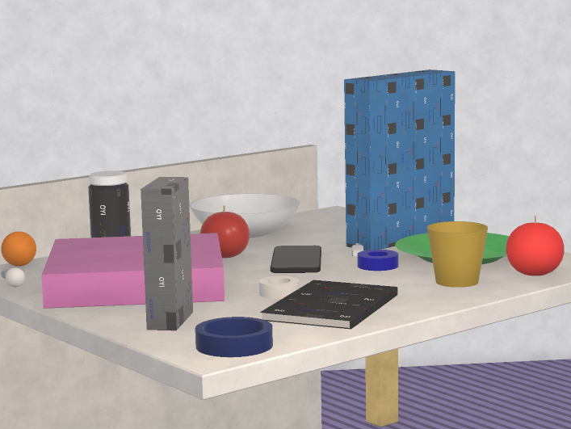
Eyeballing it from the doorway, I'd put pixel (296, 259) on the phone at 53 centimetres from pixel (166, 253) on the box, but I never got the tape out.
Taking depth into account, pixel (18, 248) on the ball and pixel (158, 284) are 44 centimetres apart.
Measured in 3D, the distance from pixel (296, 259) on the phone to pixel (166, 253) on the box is 40 centimetres.
